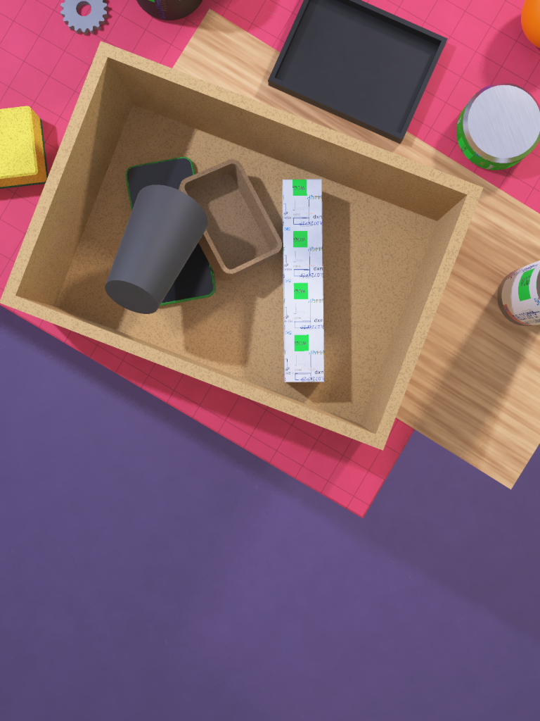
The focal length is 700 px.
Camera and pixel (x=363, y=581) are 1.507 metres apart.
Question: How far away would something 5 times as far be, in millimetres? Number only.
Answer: 7535

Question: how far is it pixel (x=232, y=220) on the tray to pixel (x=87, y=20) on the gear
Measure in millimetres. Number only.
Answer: 271

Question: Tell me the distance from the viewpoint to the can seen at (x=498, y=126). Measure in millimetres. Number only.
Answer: 732

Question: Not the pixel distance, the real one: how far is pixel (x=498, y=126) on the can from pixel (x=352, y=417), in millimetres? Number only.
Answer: 344

